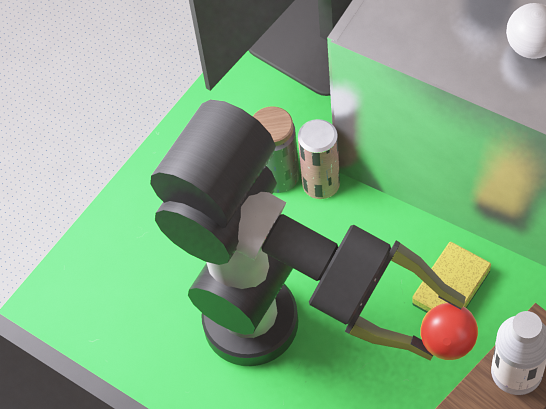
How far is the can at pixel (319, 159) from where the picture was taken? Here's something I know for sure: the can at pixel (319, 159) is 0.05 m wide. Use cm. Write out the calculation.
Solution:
Actual size ~ 5.0 cm, as given
Opposite edges: (300, 160), (338, 158)
Size in the image = sqrt((338 - 300)**2 + (160 - 158)**2) = 38 px
Focal length ~ 1380 px
Distance from the camera = focal length * actual size / size in the image = 1380 * 5.0 / 38 = 181.6 cm
